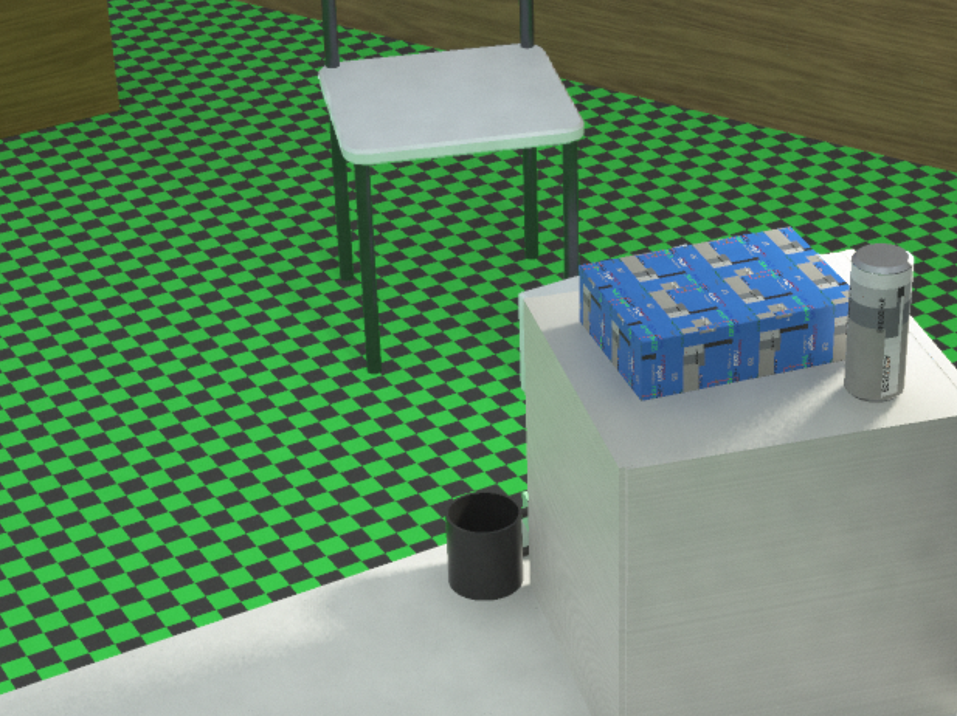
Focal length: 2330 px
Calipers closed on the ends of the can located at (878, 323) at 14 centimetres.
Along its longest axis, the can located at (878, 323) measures 14 centimetres.
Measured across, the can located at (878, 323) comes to 5 centimetres.
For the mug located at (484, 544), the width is 8 centimetres.
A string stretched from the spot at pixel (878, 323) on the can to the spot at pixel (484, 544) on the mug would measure 52 centimetres.
